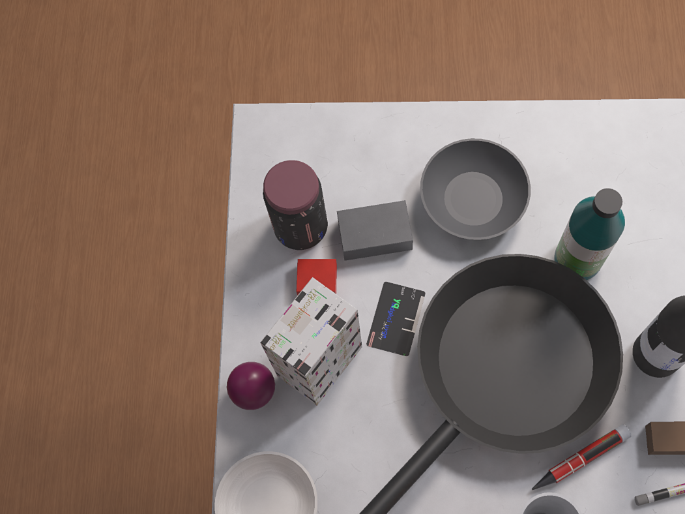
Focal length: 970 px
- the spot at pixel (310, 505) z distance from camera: 110.1 centimetres.
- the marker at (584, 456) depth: 110.4 centimetres.
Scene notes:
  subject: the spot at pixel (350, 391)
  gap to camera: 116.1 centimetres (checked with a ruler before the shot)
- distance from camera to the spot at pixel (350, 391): 116.1 centimetres.
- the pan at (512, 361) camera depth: 115.9 centimetres.
